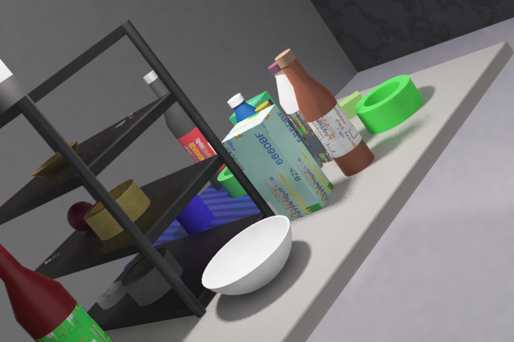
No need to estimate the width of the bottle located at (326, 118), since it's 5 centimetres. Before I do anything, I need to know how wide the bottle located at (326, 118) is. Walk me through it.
Physical size = 5.0 cm (as stated)
No estimate is needed, so the answer is 5.0 cm.
